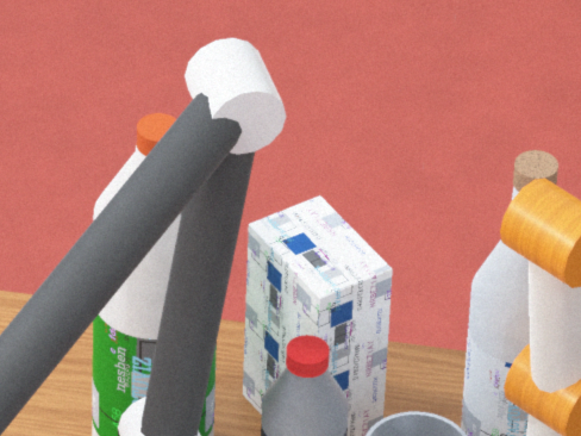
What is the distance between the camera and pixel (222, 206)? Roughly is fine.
Pixel (222, 206) sits 3.3 m from the camera.
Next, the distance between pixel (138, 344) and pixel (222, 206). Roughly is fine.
Measured in 3D, the distance from pixel (138, 344) to pixel (222, 206) is 0.2 m.
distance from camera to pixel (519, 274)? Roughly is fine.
The z-distance from the camera to pixel (519, 274) is 3.4 m.
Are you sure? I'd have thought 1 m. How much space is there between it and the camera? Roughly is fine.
Measured from the camera, pixel (519, 274) is 3.4 m away.
